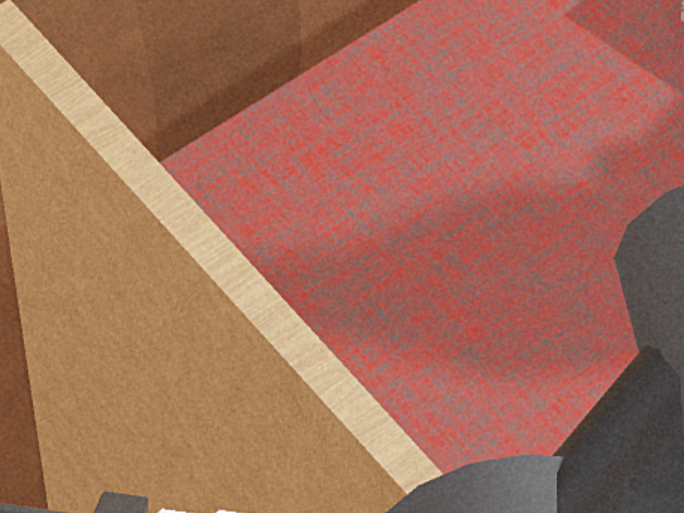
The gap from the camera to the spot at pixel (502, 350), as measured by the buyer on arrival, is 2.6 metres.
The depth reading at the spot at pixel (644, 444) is 2.1 metres.
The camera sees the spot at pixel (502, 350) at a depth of 2.6 metres.
